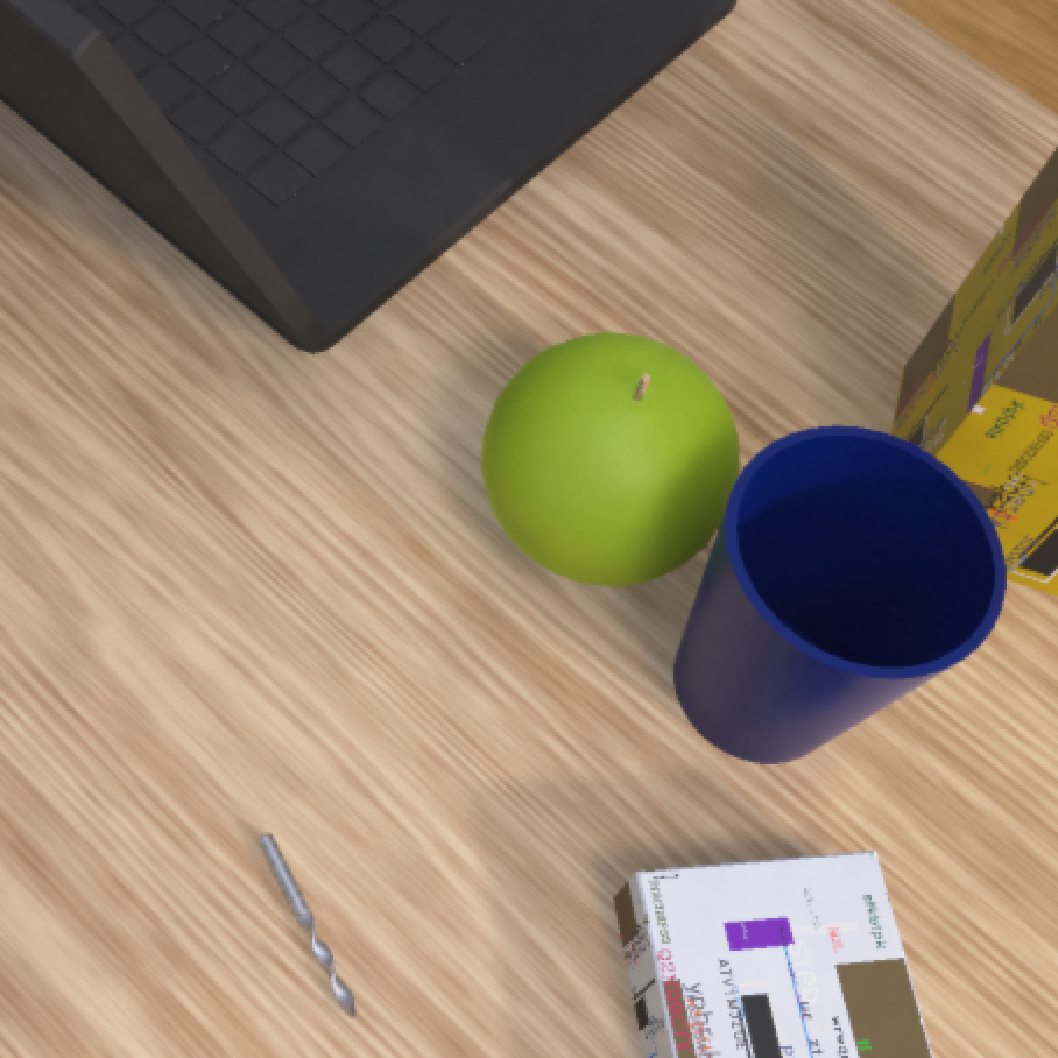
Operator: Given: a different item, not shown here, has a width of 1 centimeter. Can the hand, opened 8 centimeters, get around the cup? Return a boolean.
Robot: False
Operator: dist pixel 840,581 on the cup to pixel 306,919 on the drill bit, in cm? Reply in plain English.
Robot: The 3D distance between pixel 840,581 on the cup and pixel 306,919 on the drill bit comes to 18 centimeters.
